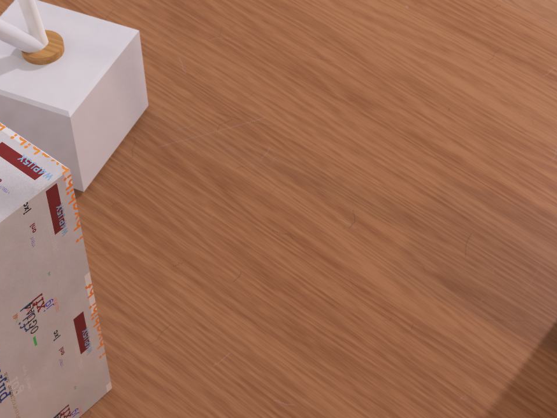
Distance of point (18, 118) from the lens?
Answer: The camera is 75.6 cm from point (18, 118).
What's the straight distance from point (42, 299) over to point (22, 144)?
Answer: It's about 7.1 cm.
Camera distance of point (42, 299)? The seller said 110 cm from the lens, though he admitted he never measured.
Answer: Roughly 60.1 cm from the viewpoint.
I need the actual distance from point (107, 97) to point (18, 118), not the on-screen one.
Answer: Straight line: 5.1 cm.
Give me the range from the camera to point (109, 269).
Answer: That's 74.3 cm.
